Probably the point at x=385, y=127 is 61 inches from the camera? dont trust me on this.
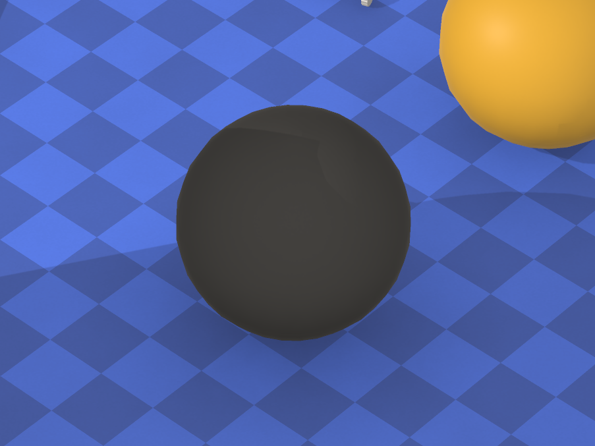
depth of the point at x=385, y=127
It's about 44.1 inches away.
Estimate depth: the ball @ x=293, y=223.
Its depth is about 39.5 inches.
